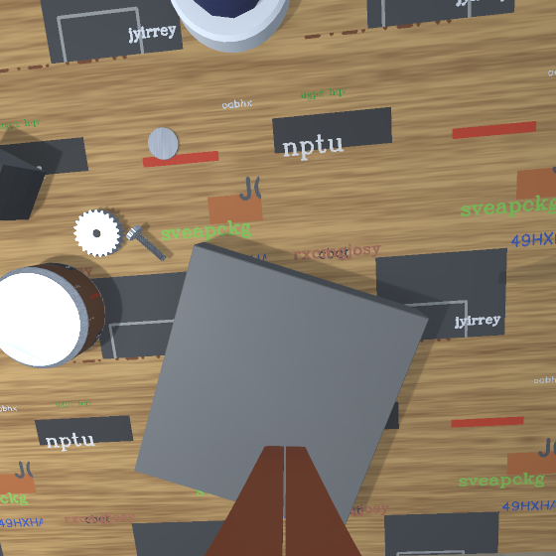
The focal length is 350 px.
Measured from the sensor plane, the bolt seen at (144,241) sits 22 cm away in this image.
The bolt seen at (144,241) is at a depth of 22 cm.
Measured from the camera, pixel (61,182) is 22.3 cm away.
